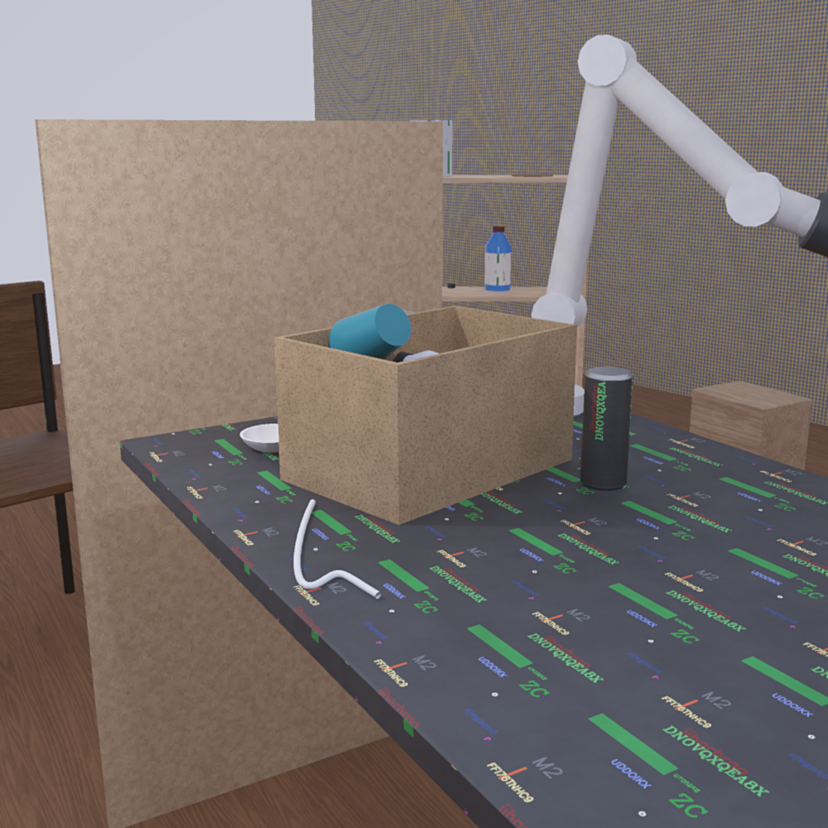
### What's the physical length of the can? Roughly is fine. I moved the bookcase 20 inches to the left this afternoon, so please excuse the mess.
5 inches

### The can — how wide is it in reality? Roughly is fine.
2 inches

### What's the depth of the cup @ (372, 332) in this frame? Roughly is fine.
43 inches

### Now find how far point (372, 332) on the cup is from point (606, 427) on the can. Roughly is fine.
11 inches

